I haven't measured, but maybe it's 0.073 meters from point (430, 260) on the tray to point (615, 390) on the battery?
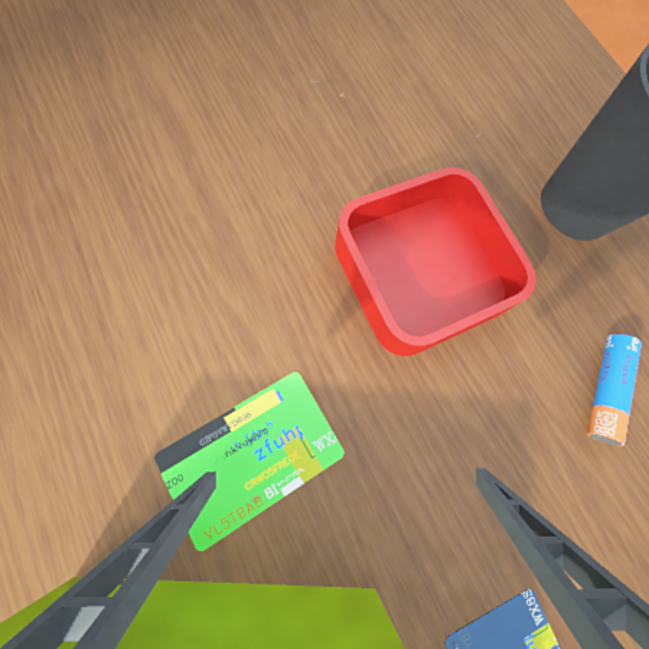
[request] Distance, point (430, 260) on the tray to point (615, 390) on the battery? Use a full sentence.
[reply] As the crow flies, point (430, 260) on the tray to point (615, 390) on the battery is 0.133 meters.
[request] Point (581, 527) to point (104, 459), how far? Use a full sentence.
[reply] The Euclidean distance from point (581, 527) to point (104, 459) measures 0.261 meters.
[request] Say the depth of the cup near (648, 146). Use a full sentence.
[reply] The depth at the cup near (648, 146) is 0.184 meters.
